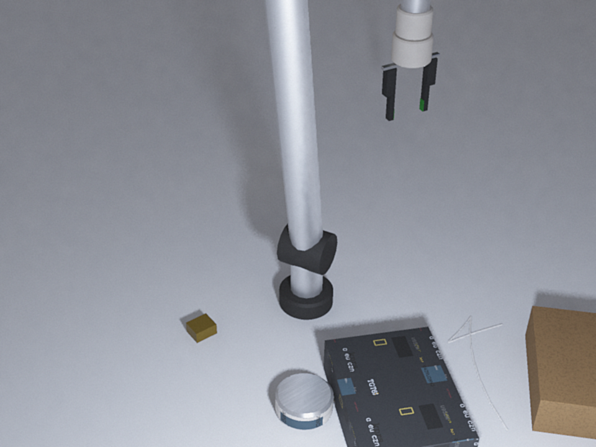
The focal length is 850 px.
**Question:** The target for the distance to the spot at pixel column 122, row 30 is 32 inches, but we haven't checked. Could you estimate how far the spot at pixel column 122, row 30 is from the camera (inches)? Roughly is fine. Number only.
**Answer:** 91

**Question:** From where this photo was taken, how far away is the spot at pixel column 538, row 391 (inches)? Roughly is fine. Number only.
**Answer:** 48

